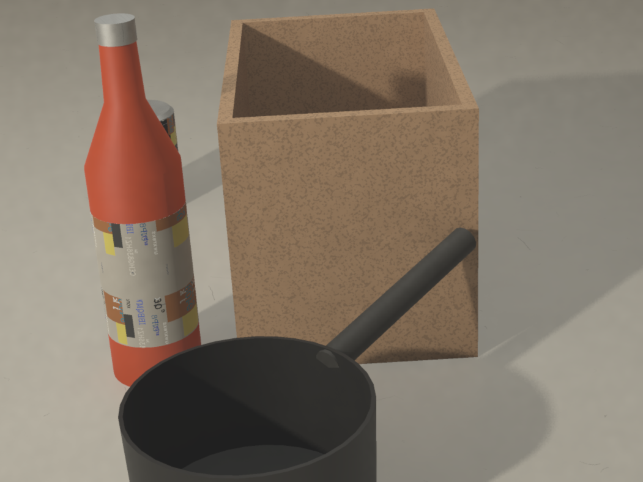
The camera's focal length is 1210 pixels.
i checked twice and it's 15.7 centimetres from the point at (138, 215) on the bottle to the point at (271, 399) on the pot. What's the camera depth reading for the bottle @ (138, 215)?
83.4 centimetres

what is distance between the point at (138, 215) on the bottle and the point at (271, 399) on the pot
15.7 centimetres

